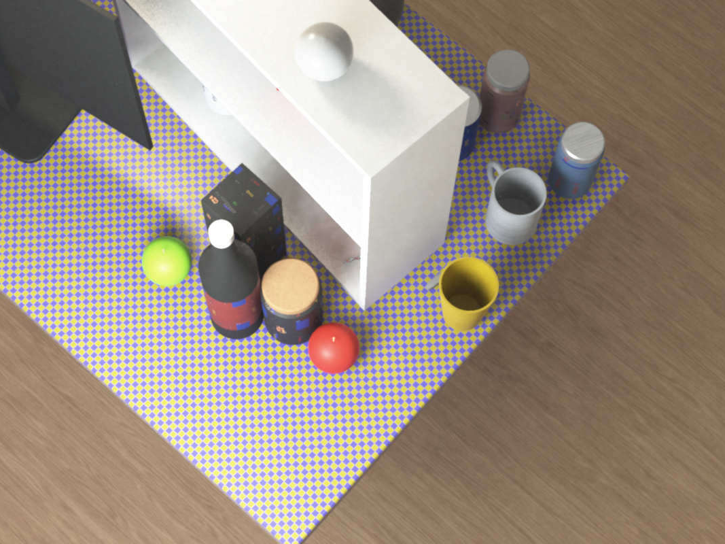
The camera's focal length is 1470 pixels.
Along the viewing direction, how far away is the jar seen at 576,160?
7 ft

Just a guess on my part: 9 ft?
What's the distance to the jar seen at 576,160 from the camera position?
7 ft

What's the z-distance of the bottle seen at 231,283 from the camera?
6 ft

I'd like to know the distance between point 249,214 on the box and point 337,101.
1 ft

